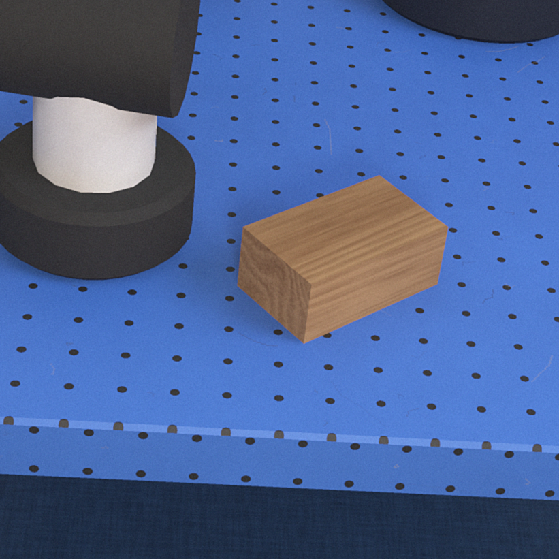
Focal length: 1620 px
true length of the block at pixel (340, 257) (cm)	9
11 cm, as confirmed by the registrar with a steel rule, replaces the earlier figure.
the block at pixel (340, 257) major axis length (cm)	11
